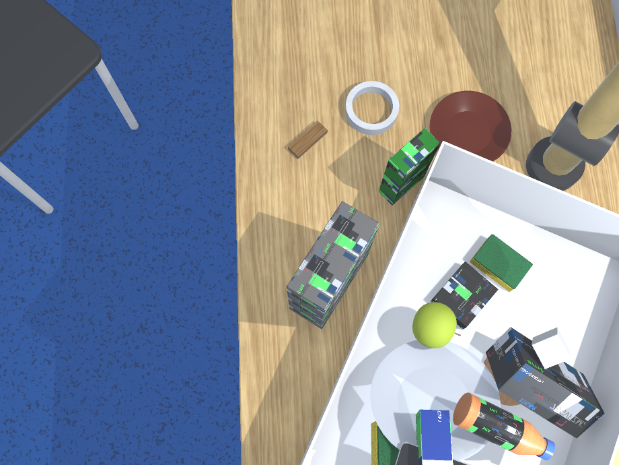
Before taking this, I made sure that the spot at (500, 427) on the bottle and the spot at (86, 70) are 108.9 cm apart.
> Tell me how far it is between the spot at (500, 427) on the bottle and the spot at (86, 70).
108.9 cm
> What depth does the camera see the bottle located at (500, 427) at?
78.5 cm
